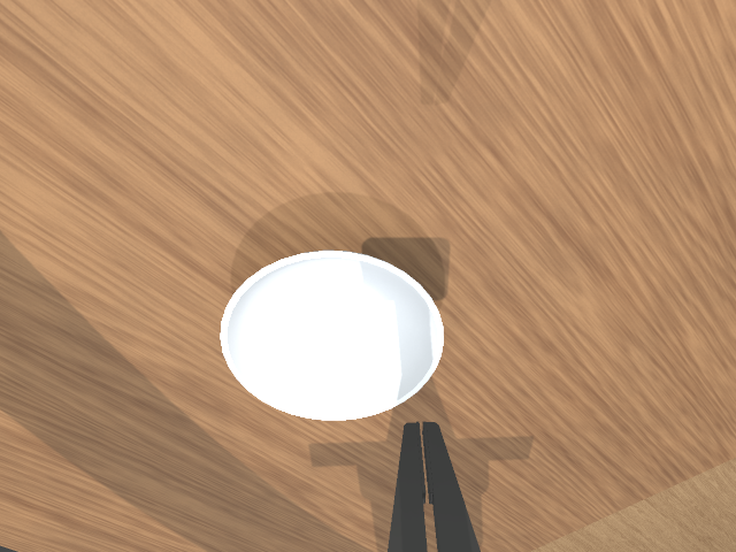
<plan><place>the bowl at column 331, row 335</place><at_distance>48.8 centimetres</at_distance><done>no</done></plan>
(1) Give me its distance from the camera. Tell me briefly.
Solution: It's about 23 centimetres away.
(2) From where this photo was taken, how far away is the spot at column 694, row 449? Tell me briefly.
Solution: Somewhere near 29.7 centimetres.
